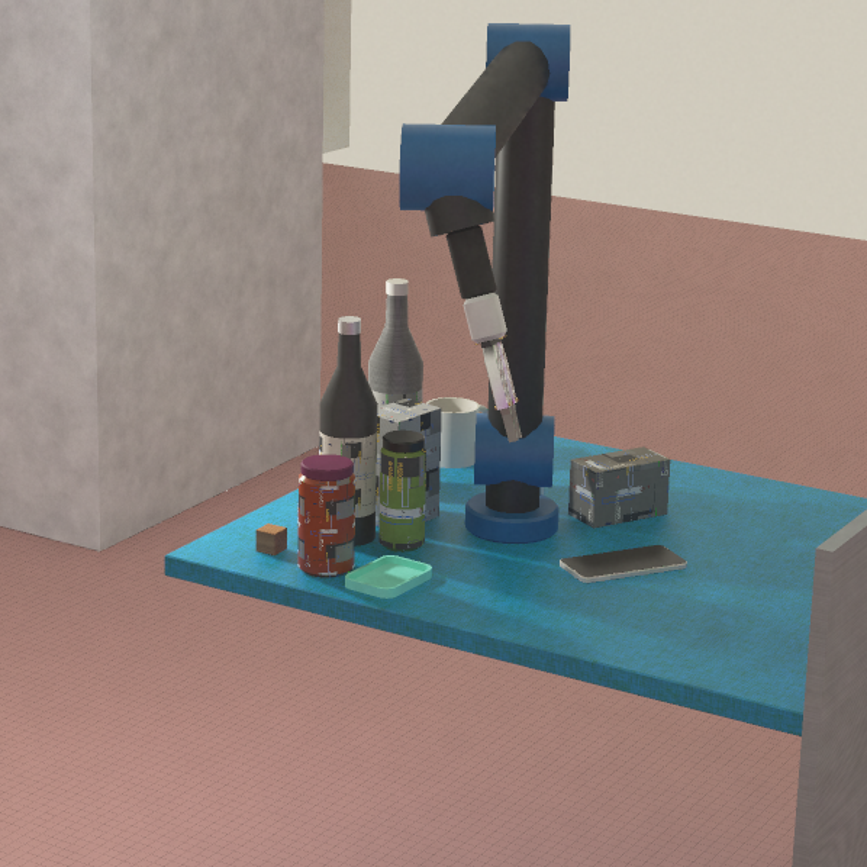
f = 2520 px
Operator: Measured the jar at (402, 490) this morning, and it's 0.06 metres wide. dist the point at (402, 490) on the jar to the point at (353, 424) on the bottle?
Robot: Around 0.11 metres
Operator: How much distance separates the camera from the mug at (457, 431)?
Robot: Around 3.71 metres
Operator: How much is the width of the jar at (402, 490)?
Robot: 0.06 metres
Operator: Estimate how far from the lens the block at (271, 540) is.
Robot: Around 3.37 metres
